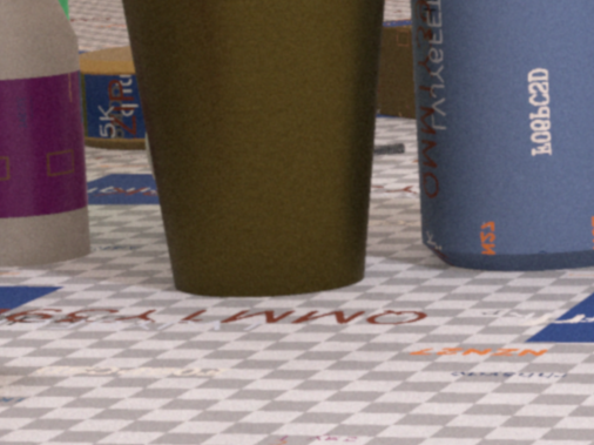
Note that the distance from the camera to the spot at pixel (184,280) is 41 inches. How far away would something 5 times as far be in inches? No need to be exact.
That would be 205 inches.

